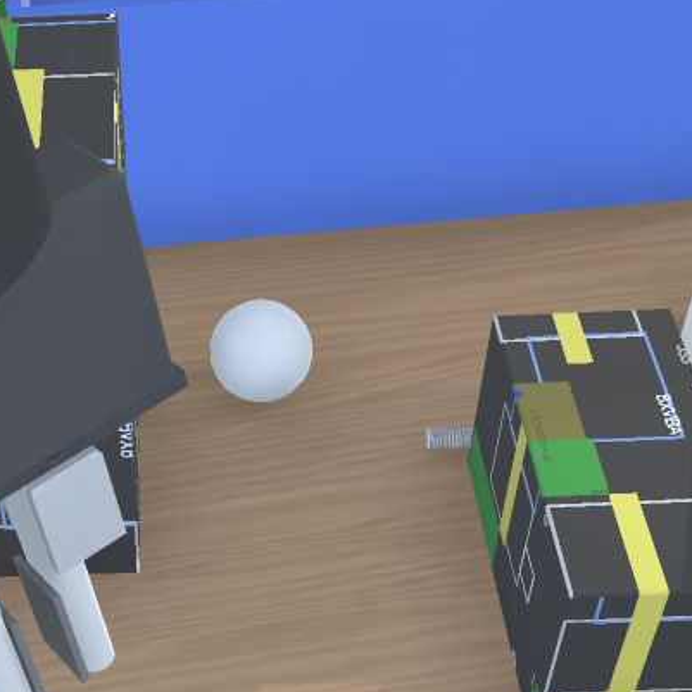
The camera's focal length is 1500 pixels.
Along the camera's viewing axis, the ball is 56.5 centimeters out.
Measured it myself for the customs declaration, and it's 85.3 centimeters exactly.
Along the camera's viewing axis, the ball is 85.3 centimeters out.
